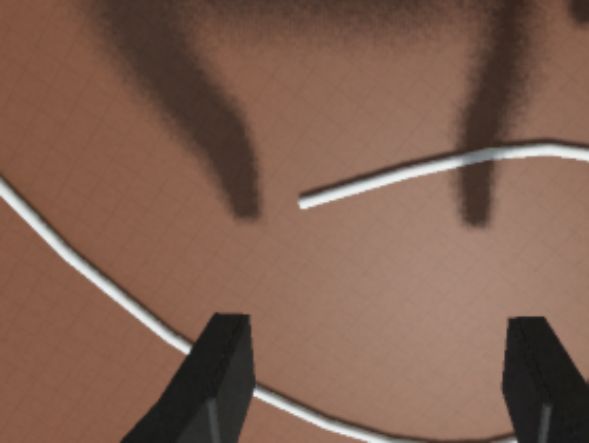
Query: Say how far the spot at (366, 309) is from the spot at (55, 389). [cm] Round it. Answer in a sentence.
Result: It comes to 12 cm.
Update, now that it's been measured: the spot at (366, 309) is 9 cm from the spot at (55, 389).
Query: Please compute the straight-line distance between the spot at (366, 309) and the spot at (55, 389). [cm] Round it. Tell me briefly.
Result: Straight line: 9 cm.
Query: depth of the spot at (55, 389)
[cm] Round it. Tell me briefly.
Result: Depth: 16 cm.
